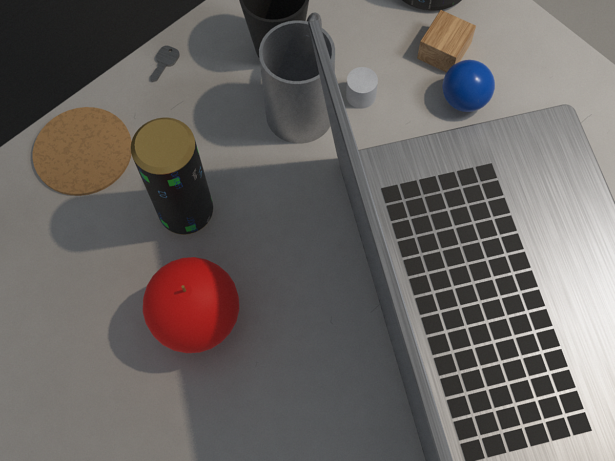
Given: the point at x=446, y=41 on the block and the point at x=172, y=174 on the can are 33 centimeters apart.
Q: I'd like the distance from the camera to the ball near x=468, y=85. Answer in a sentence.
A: The ball near x=468, y=85 sits 79.3 centimeters from the camera.
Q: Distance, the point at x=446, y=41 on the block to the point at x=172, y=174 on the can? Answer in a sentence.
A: The vector from the point at x=446, y=41 on the block to the point at x=172, y=174 on the can has a length of 33 centimeters.
